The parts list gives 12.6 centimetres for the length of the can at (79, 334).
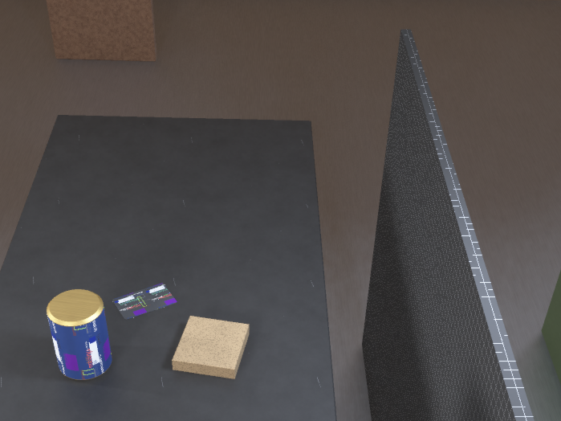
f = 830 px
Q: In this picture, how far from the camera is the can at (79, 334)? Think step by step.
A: Physical size ≈ 12.6 cm (from the question)
Opposite edges: (71, 290), (89, 379)
Size in the image = √((89 - 71)² + (379 - 290)²) = 91 px
Distance = focal length × physical size / size in the image = 830 × 12.6 / 91 = 114.9 cm
